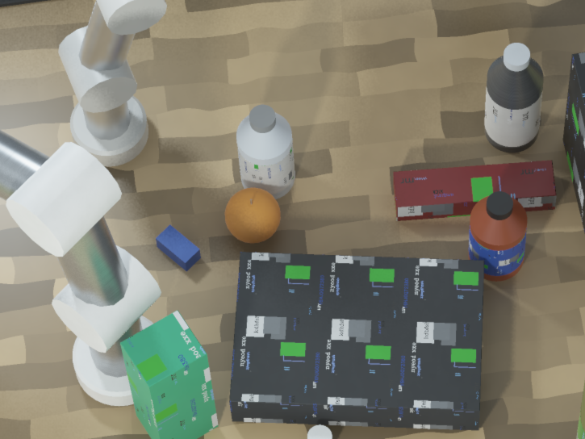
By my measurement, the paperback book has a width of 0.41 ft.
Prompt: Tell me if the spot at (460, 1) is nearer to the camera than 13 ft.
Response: yes

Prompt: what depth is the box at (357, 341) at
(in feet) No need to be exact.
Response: It's 10 ft away.

